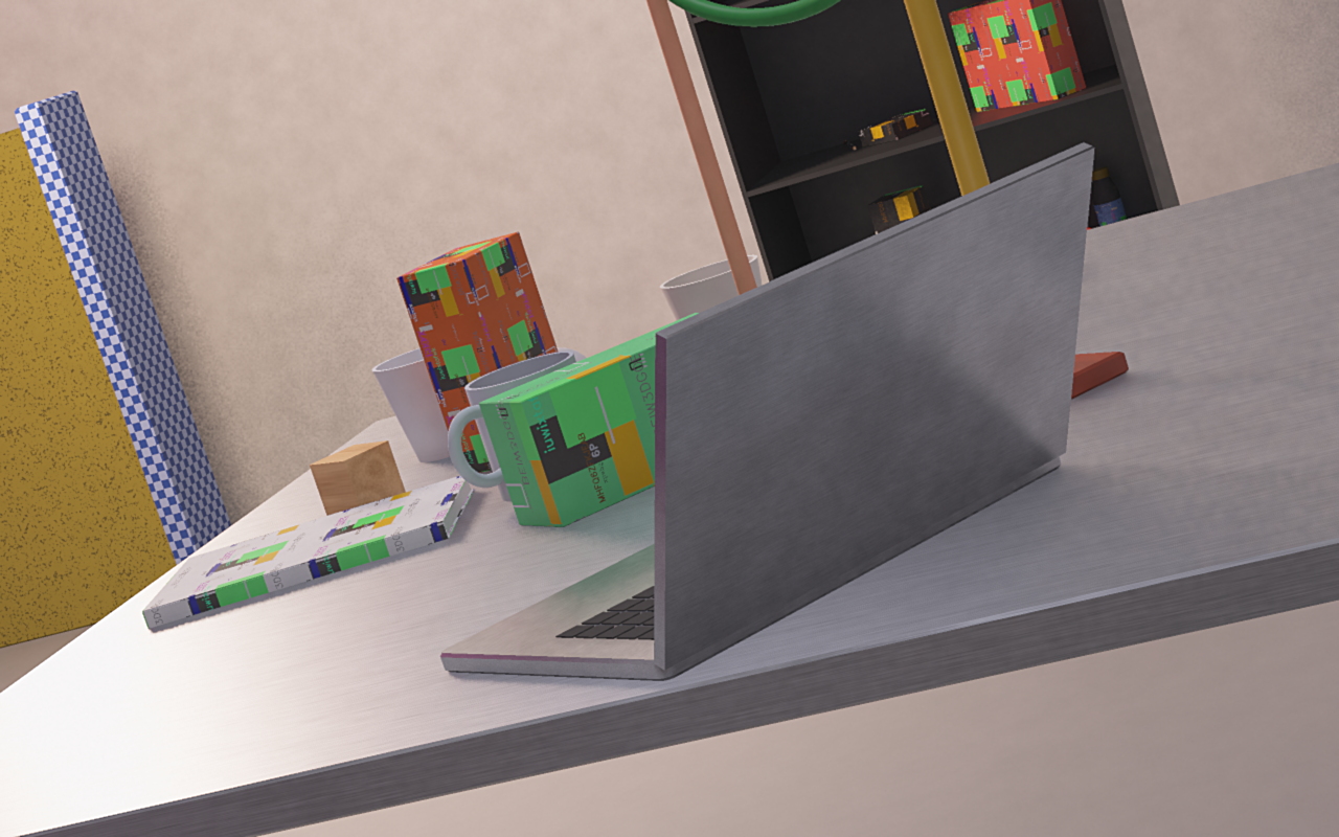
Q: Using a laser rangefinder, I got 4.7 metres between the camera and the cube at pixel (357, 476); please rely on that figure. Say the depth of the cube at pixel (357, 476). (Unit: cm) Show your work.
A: Depth: about 470.0 cm, as given
No estimate is needed, so the answer is 470.0 cm.
